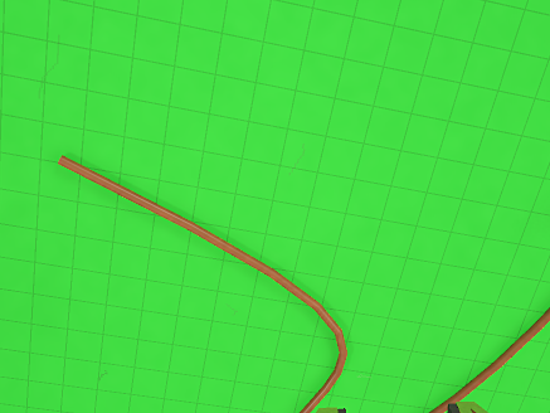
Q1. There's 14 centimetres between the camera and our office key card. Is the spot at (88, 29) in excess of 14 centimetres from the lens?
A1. Yes

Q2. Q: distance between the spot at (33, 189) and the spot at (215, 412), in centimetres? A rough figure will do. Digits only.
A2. 11

